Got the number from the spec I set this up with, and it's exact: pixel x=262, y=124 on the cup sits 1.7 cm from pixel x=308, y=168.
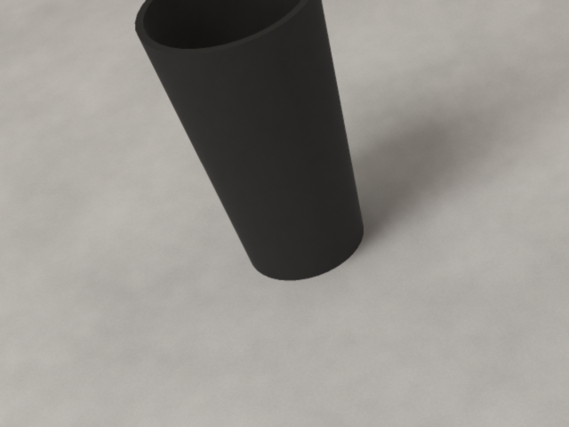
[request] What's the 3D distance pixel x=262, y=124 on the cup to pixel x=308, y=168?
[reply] According to the information above, 1.7 cm.
